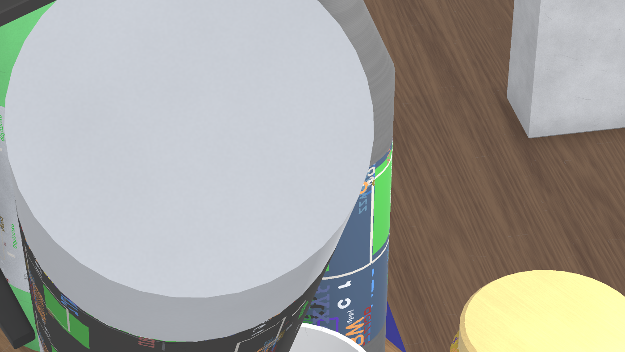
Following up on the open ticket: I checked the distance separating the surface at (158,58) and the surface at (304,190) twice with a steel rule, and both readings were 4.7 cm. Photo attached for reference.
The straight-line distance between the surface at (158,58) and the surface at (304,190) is 4.7 cm.
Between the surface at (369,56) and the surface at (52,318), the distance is 46.1 cm.
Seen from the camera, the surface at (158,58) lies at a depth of 42.3 cm.
